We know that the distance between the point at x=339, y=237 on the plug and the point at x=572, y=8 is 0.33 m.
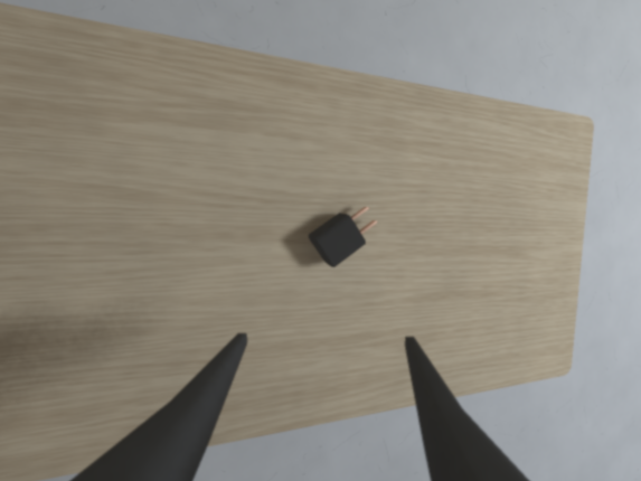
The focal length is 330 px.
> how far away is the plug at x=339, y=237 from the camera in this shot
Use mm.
229 millimeters
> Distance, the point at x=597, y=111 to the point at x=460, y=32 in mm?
186 millimeters
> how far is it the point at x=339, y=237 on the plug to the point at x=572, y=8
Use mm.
330 millimeters
